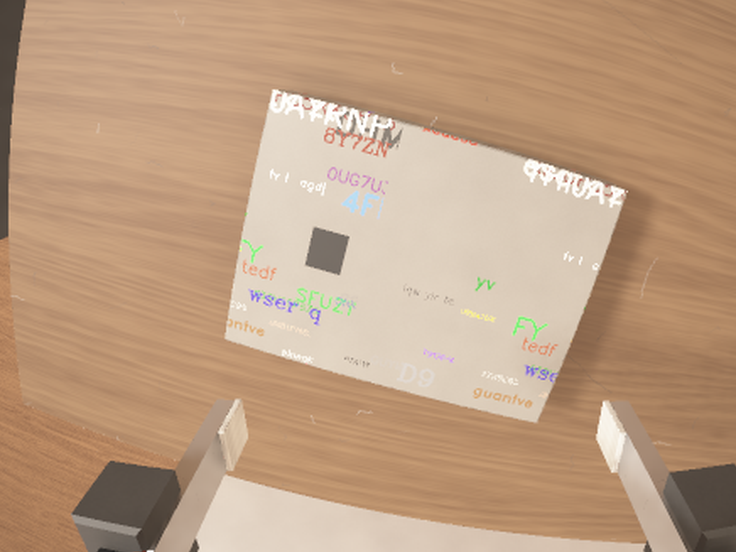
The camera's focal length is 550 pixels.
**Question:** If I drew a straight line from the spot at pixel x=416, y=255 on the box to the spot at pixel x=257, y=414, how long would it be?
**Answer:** 0.138 metres.

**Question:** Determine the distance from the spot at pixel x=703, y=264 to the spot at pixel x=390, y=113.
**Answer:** 0.172 metres.

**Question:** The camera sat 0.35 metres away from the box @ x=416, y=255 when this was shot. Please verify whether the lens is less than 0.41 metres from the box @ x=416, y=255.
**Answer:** Yes.

